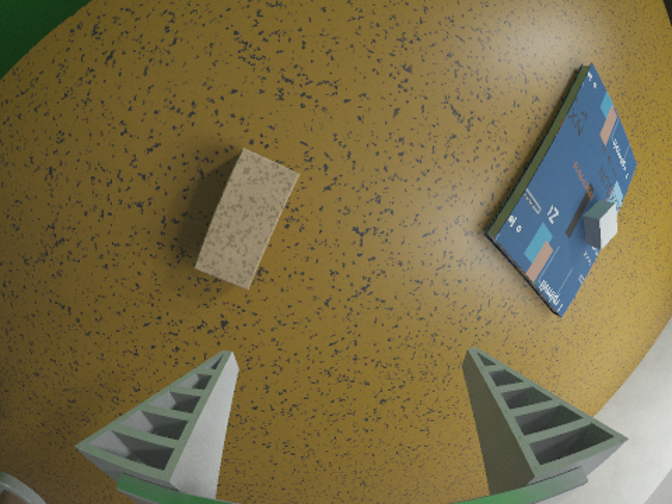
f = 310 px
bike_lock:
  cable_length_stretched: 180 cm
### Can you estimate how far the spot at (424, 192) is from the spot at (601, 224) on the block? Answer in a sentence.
I'd say 17.6 cm.

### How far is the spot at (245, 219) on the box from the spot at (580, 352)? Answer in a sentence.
That's roughly 41.6 cm.

